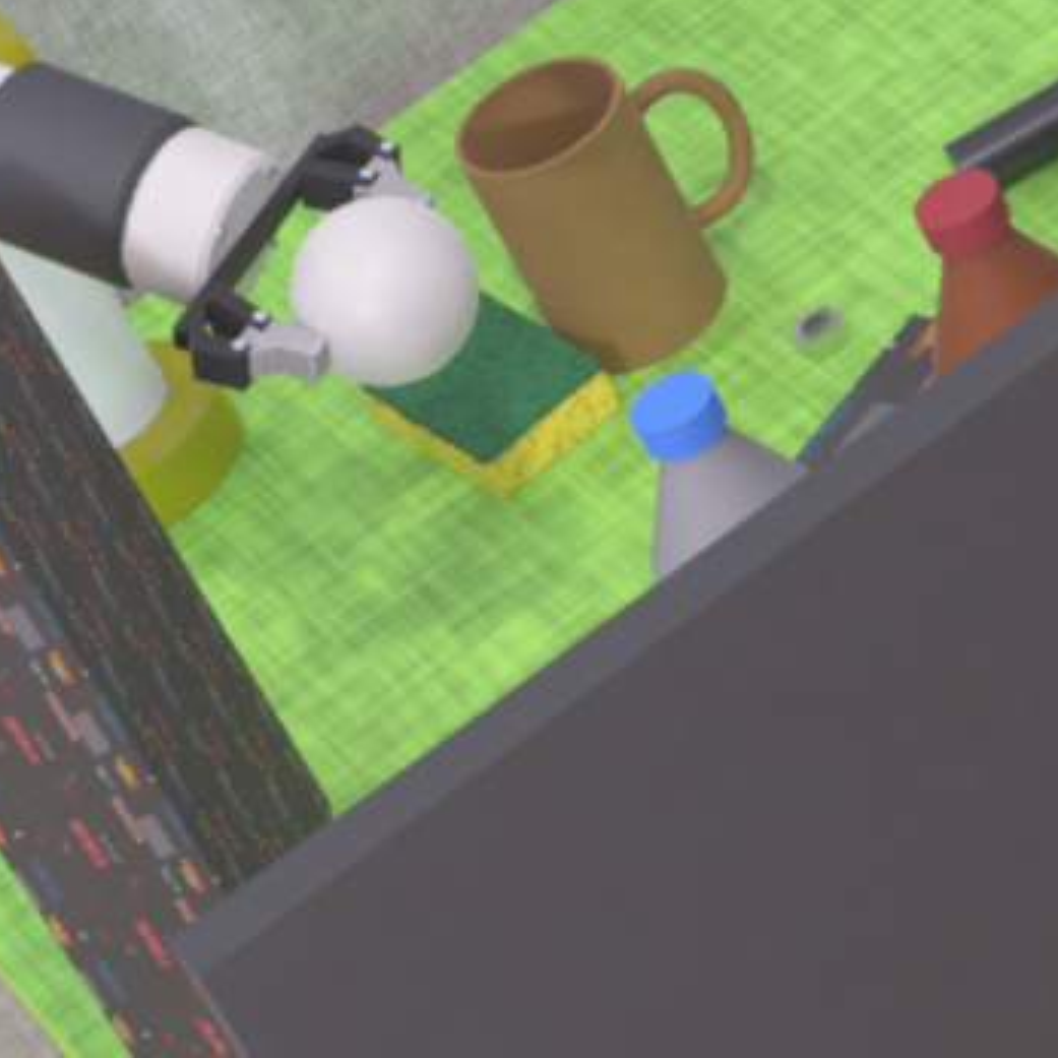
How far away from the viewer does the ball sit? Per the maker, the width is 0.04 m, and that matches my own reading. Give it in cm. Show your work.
True size ≈ 4.0 cm, as given
Edges: (326, 336), (458, 233)
Apparent size = √((458 - 326)² + (336 - 233)²) = 167 px
Focal length ≈ 6780 px
Depth = focal length · true size / apparent size = 6780 · 4.0 / 167 = 162.4 cm
